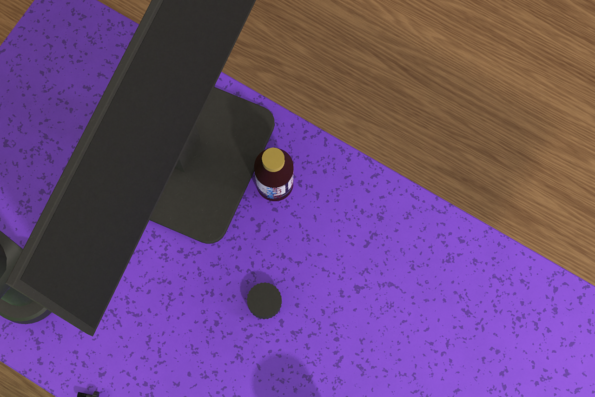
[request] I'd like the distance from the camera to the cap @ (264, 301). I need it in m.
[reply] 1.334
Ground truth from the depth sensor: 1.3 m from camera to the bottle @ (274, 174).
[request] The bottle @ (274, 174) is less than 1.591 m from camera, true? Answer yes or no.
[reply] Yes.
